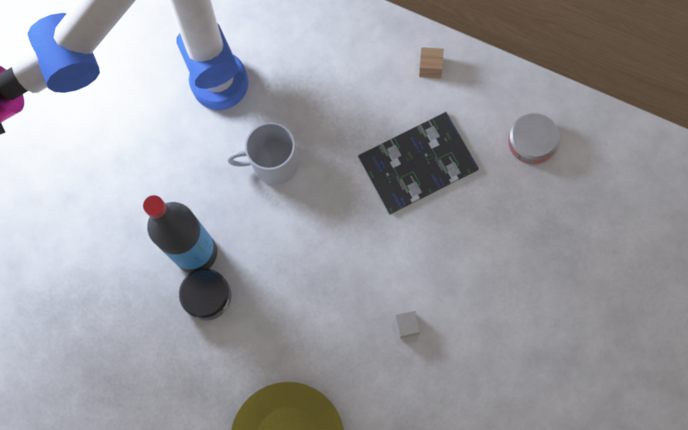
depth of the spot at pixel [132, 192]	5.5 feet
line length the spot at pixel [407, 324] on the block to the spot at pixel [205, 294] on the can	1.1 feet
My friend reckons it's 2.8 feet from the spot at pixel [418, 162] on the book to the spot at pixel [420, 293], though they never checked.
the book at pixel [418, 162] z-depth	5.5 feet
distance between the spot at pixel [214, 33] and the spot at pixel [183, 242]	1.1 feet
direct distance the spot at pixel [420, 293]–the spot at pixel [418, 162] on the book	0.8 feet
